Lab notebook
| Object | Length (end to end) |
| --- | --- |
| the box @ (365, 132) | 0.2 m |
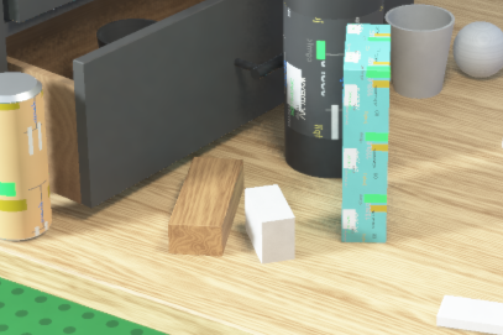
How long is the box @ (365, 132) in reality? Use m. 0.2 m
